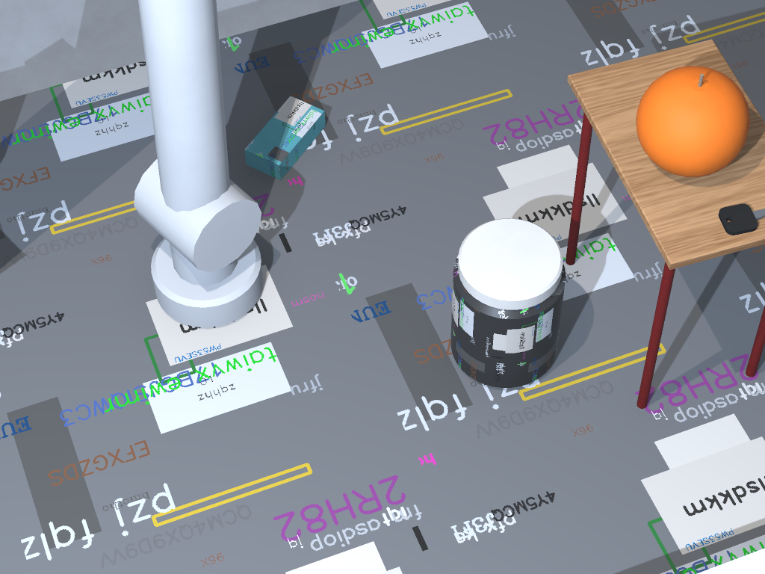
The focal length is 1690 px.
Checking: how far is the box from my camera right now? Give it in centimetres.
144.8 cm.
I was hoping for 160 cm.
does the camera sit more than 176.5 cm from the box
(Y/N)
N.
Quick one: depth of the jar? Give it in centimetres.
Approximately 122.7 cm.
